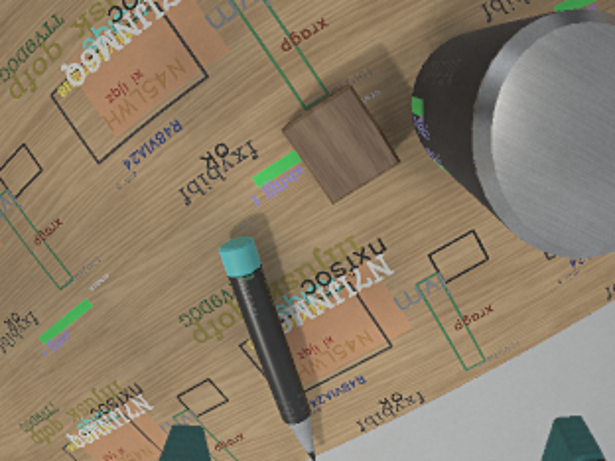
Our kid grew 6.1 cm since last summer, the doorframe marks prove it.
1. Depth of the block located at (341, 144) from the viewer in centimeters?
Maybe 20.5 centimeters.
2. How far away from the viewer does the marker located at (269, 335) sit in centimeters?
The camera is 24.6 centimeters from the marker located at (269, 335).
